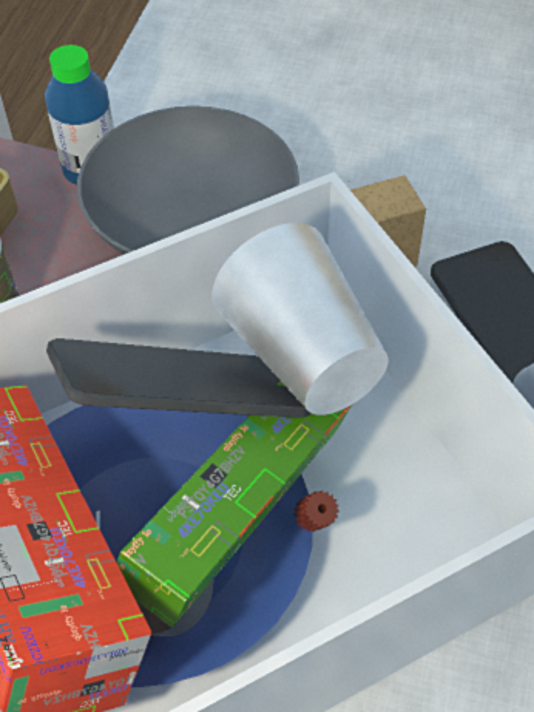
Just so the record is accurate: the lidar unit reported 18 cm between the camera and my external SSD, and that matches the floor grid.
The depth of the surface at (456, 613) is 60.5 cm.
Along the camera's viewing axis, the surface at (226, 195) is 88.8 cm out.
